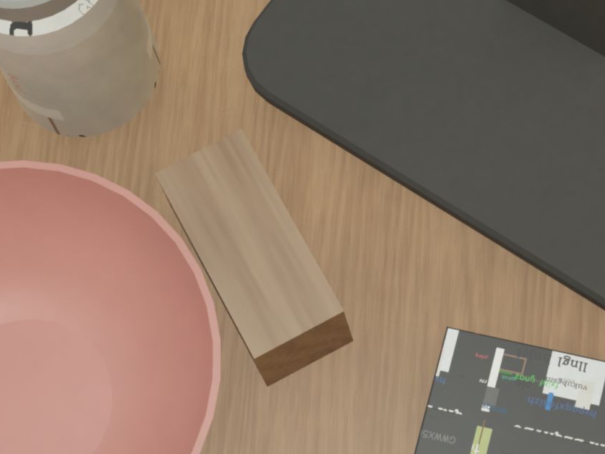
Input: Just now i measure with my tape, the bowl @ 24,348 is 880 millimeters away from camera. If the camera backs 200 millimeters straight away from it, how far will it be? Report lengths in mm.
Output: 1080 millimeters.
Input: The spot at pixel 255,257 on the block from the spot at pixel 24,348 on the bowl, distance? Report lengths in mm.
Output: 108 millimeters.
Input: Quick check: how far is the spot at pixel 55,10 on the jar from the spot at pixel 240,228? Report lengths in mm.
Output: 114 millimeters.
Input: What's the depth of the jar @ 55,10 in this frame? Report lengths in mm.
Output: 813 millimeters.
